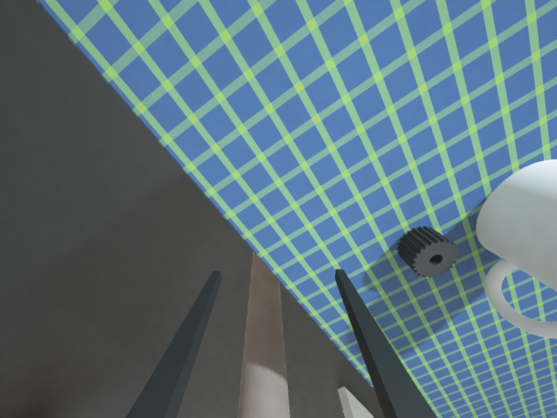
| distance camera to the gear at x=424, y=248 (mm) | 165 |
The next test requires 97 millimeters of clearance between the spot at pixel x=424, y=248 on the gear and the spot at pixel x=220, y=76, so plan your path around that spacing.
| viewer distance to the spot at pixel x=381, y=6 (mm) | 123 |
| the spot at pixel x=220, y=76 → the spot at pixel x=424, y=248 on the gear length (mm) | 189 |
